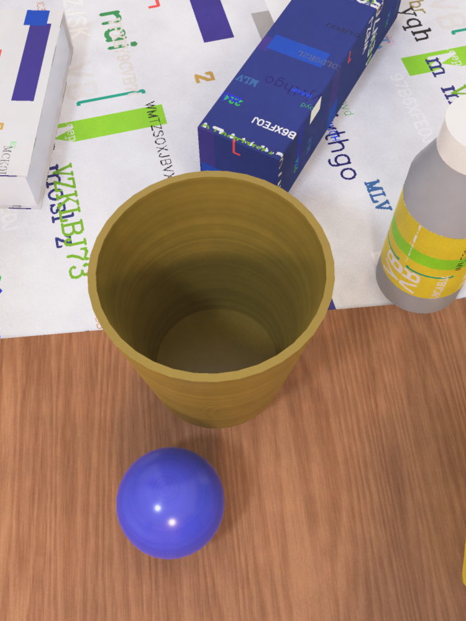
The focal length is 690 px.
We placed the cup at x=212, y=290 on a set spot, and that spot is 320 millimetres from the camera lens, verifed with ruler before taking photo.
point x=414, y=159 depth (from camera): 281 millimetres
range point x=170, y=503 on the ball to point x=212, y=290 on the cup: 106 millimetres
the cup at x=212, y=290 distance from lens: 320 millimetres
